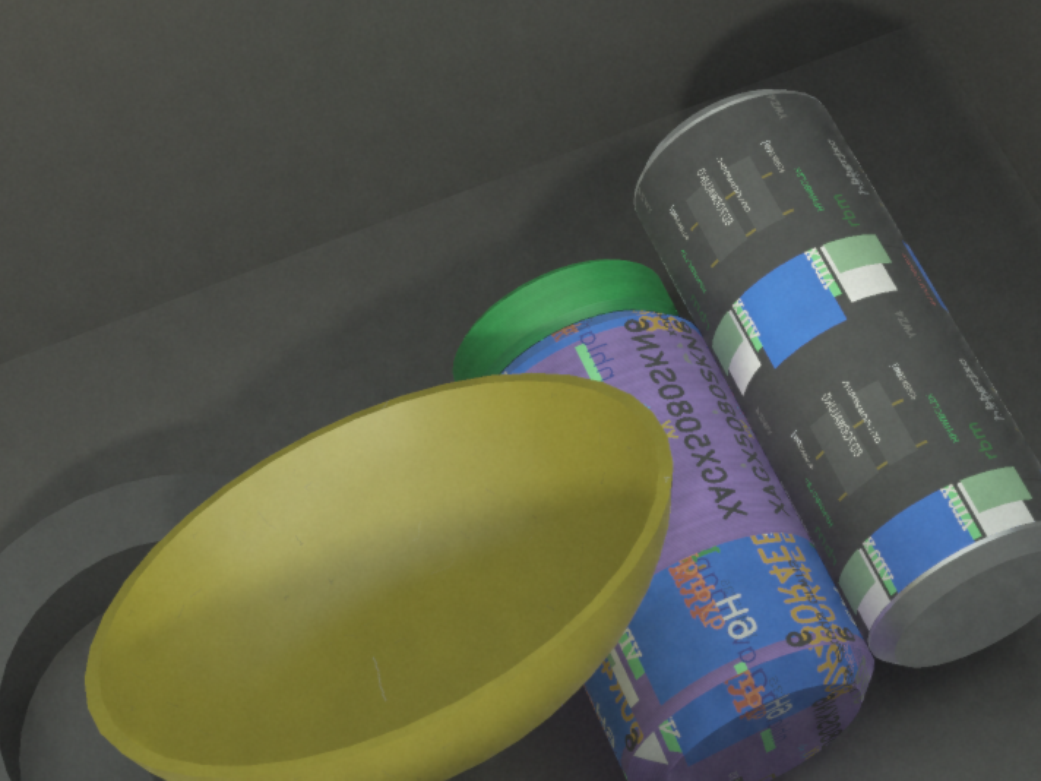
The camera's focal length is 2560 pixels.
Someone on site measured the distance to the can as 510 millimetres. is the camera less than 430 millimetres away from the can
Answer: No
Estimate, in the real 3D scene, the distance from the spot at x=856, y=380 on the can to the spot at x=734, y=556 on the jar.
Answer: Approx. 43 millimetres
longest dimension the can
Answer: Approx. 126 millimetres
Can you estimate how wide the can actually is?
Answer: Approx. 46 millimetres
